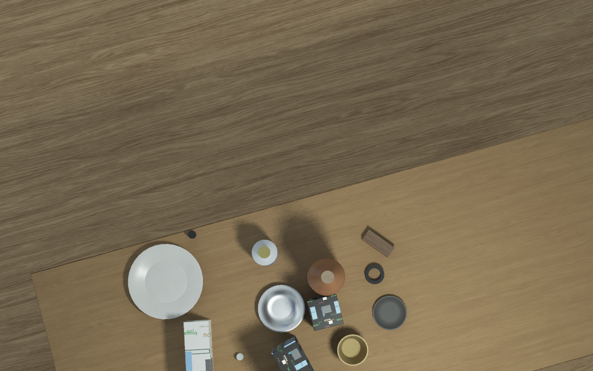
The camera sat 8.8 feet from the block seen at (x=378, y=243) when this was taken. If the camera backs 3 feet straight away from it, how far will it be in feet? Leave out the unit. 11.8
